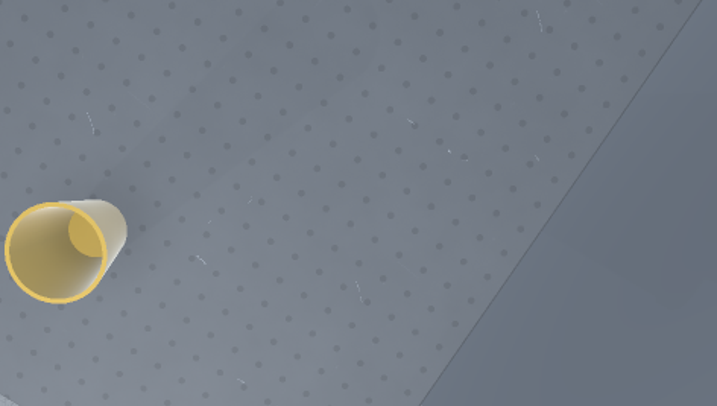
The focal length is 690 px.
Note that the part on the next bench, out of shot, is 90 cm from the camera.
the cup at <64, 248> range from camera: 49.3 cm
